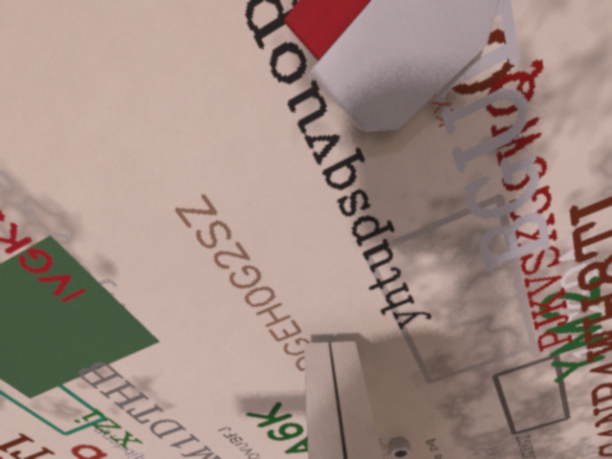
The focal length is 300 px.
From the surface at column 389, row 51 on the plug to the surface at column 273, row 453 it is 17.9 centimeters.
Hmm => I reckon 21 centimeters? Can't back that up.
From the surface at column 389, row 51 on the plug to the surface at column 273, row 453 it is 17.9 centimeters.
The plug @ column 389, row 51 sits 6.7 centimeters from the camera.
